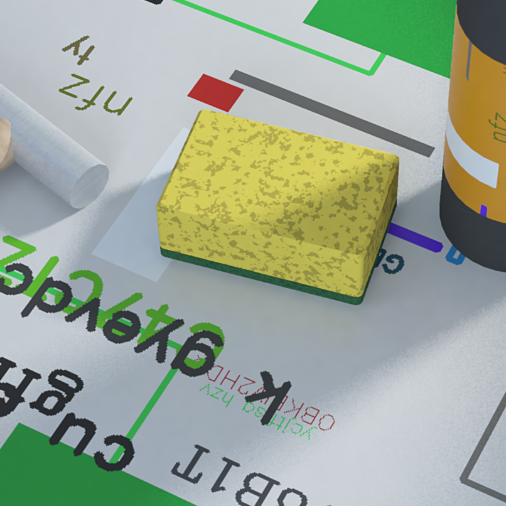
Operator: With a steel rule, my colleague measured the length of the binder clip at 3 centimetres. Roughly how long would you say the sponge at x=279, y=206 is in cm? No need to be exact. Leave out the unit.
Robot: 11
